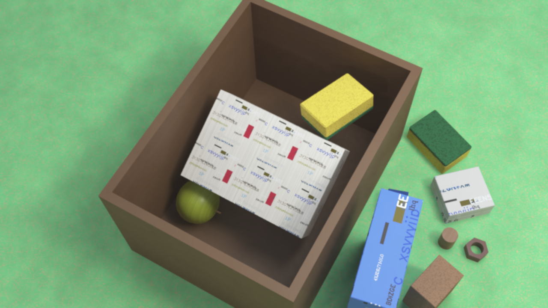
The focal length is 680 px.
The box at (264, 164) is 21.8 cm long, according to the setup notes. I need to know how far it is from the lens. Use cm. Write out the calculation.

Real size = 21.8 cm, as given
Opposite edges: (200, 133), (327, 195)
Apparent size = sqrt((327 - 200)^2 + (195 - 133)^2) = 141 px
Depth = focal length * real size / apparent size = 680 * 21.8 / 141 = 105.1 cm
